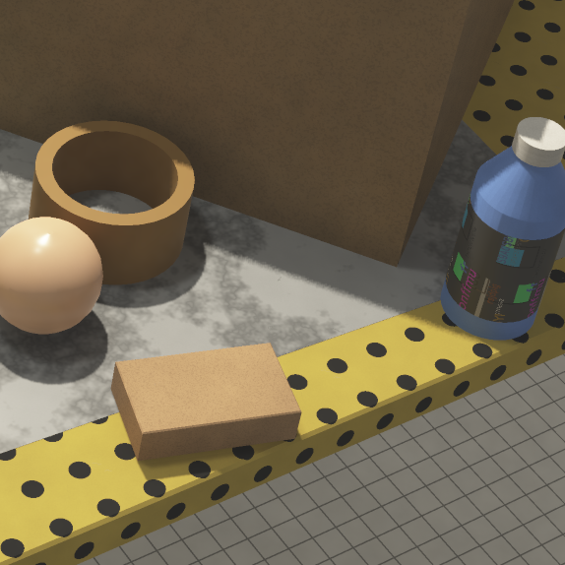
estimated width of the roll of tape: 9.4cm
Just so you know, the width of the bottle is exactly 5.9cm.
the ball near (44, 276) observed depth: 119.3cm
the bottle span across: 5.9cm
